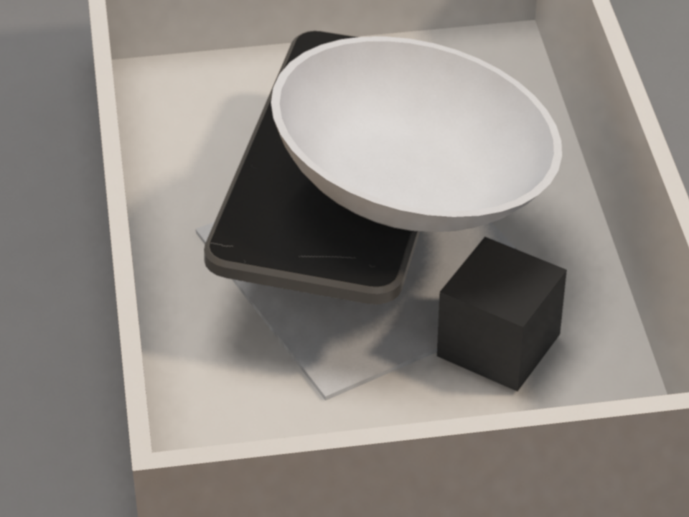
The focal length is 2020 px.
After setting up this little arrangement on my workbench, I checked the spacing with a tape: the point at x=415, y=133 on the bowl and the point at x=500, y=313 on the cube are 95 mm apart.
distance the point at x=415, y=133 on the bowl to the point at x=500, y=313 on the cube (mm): 95
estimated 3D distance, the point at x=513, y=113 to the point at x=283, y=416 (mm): 151
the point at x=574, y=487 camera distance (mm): 678
